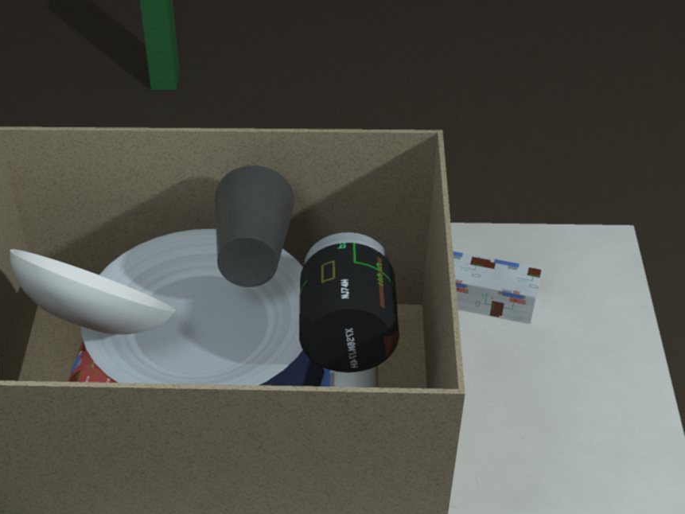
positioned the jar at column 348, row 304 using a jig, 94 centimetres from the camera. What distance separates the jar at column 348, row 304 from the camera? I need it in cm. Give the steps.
Depth = 94.0 cm (from the question)
So the depth is 94.0 cm.
